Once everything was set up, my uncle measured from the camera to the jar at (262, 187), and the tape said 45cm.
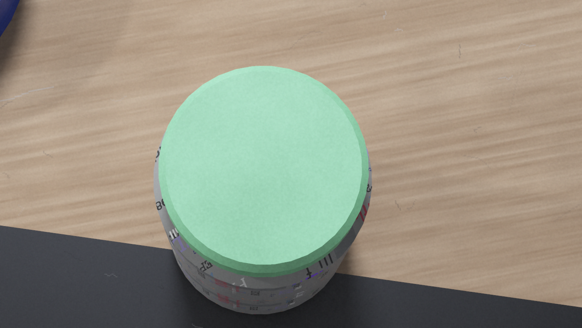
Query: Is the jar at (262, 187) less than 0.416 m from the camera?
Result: no
